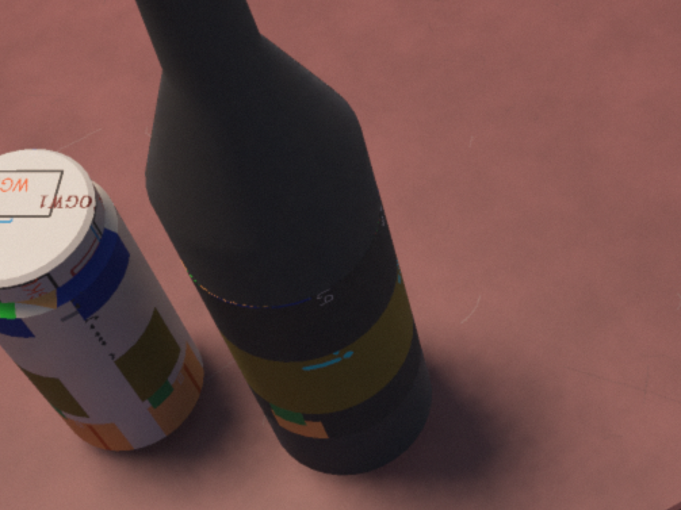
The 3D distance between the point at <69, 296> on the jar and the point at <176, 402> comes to 108 millimeters.
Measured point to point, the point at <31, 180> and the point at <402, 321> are 154 millimeters apart.
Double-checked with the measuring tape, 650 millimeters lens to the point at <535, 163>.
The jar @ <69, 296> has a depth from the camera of 497 millimeters.
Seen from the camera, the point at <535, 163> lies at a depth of 650 millimeters.
